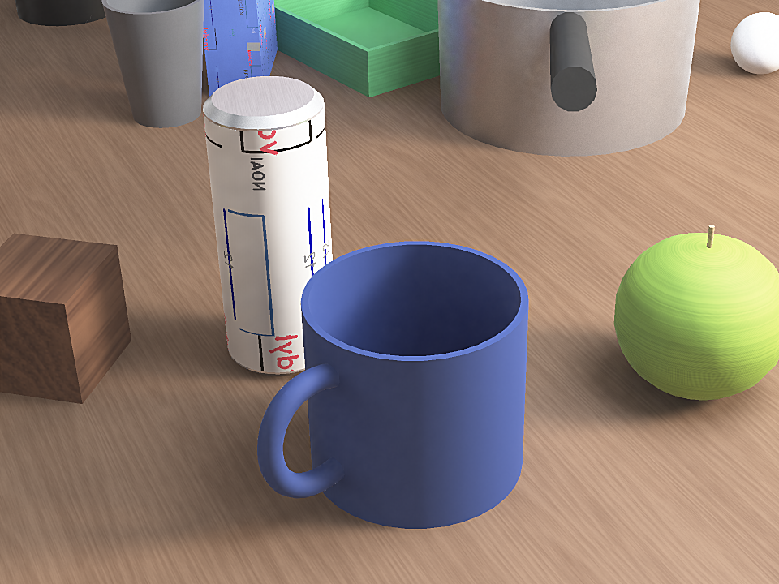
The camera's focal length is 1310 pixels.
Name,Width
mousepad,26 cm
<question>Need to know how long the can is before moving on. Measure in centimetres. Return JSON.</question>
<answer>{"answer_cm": 14}</answer>
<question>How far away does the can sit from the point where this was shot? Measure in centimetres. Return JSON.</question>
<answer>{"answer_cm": 57}</answer>
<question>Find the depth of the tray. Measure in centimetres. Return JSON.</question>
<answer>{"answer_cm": 101}</answer>
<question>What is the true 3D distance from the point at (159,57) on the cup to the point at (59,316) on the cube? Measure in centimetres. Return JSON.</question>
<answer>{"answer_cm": 30}</answer>
